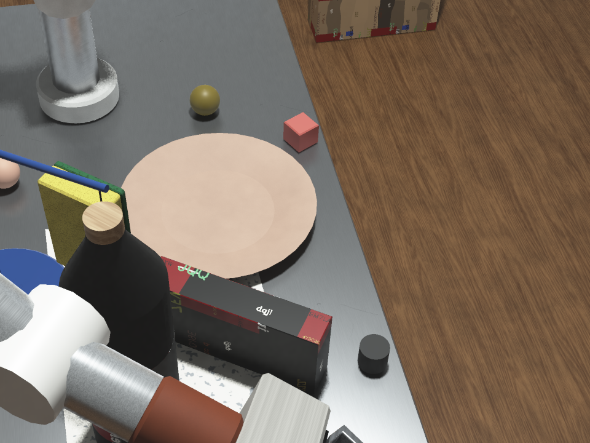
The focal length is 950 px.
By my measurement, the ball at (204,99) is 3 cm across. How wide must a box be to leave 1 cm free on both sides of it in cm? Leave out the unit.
5
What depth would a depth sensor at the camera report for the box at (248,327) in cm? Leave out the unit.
73
